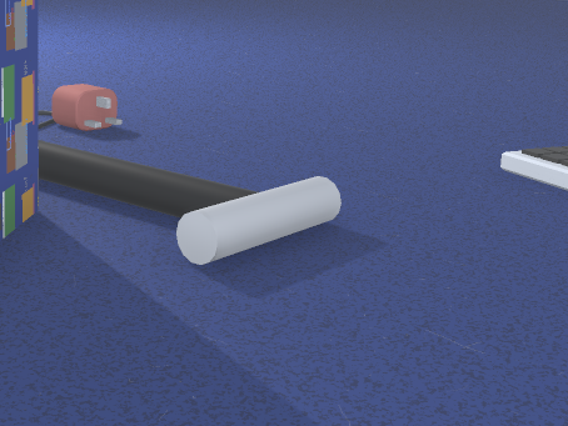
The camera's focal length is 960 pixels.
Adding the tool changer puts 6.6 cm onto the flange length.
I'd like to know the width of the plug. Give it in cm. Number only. 3.7
